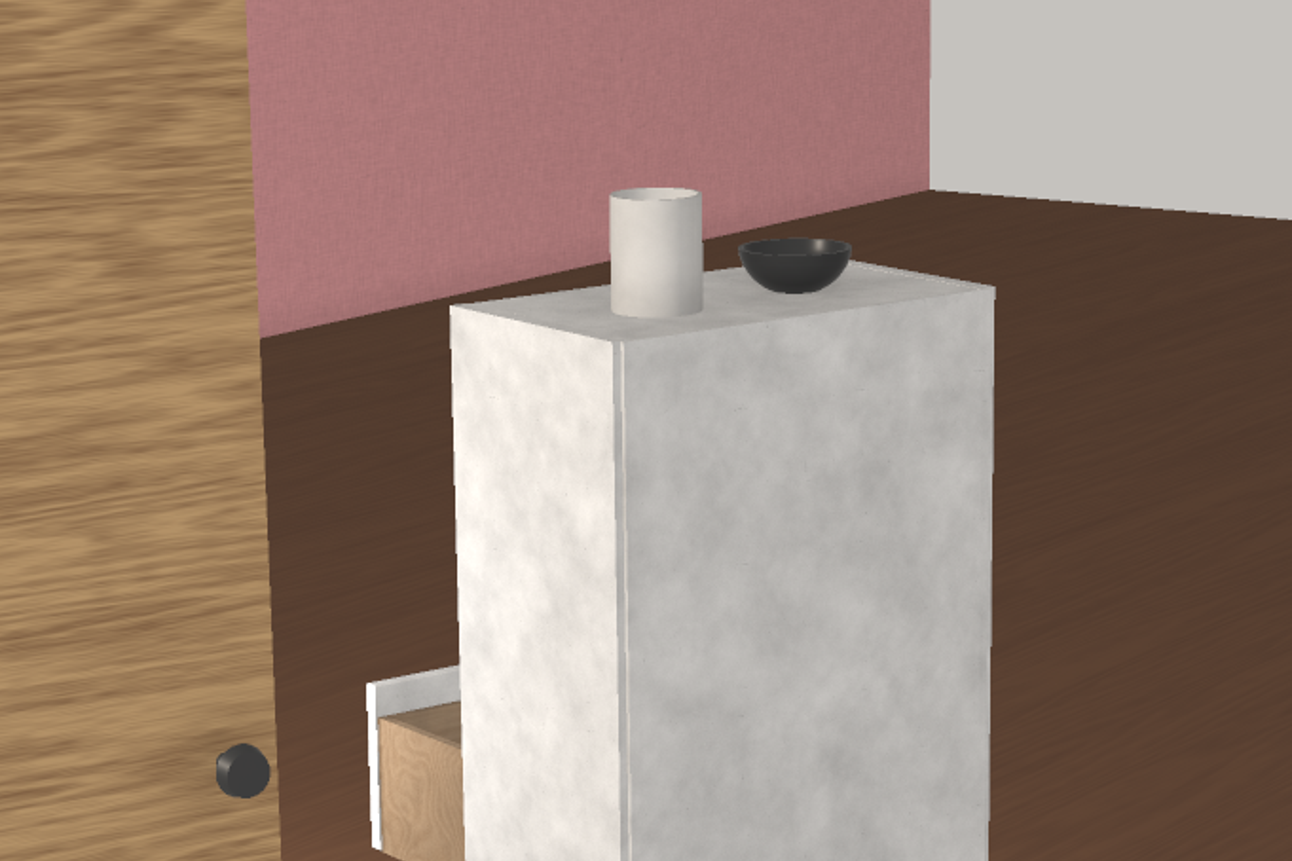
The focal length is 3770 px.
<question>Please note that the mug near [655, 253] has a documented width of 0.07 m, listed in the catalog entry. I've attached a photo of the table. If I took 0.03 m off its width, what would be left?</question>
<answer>0.04 m</answer>
